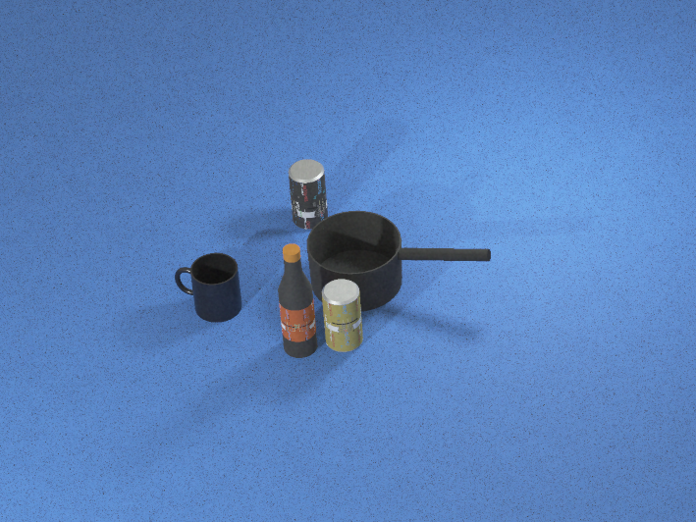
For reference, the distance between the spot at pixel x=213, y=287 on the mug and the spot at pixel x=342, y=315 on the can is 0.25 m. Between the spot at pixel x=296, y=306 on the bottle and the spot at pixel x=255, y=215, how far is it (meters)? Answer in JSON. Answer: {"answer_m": 0.42}
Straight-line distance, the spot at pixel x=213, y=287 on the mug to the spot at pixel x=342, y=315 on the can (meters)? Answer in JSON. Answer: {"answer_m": 0.25}
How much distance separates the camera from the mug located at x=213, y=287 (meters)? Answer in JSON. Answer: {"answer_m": 4.96}
